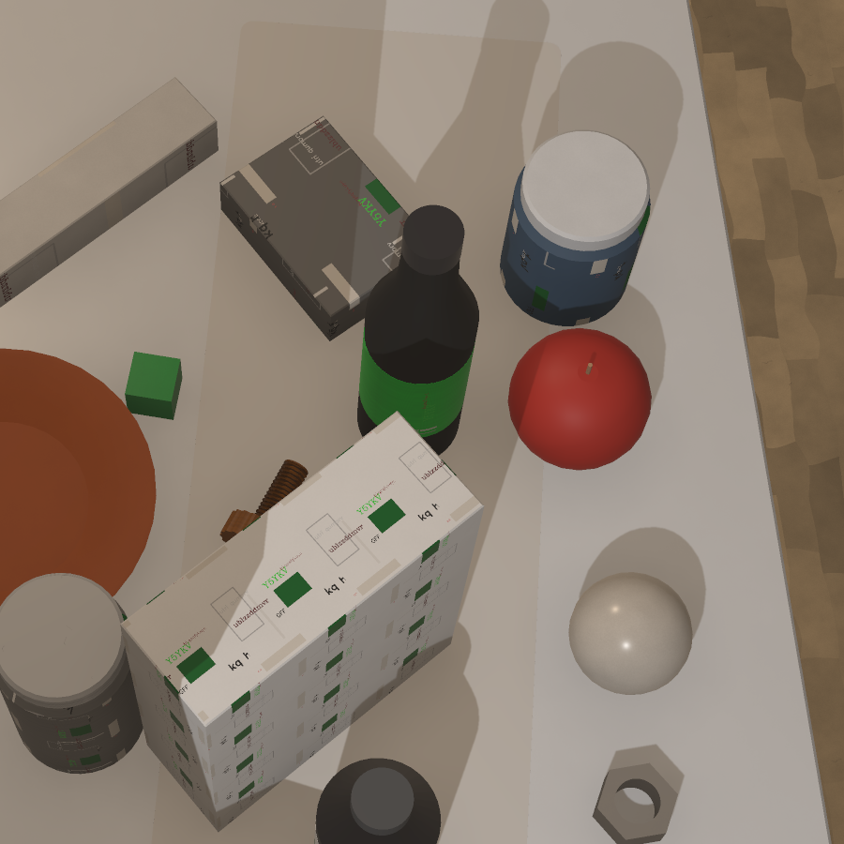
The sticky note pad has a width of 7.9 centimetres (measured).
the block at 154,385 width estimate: 3 centimetres.
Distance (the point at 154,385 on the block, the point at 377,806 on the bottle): 32 centimetres.
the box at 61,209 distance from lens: 129.1 centimetres.
